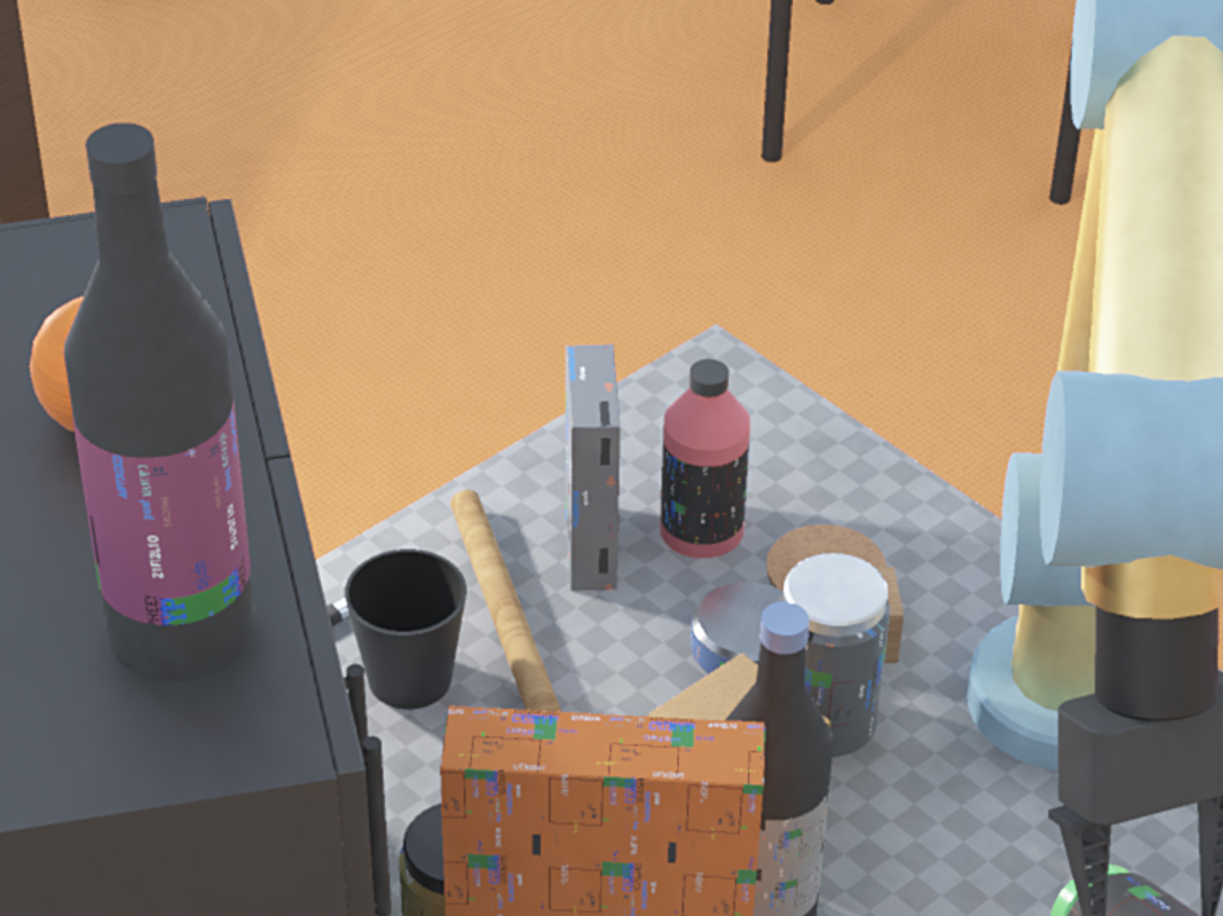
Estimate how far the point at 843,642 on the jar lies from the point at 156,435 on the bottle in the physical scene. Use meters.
0.85 m
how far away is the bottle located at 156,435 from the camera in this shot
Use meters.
1.37 m
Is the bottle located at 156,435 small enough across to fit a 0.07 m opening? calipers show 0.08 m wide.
nope
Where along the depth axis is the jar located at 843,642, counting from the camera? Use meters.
2.29 m
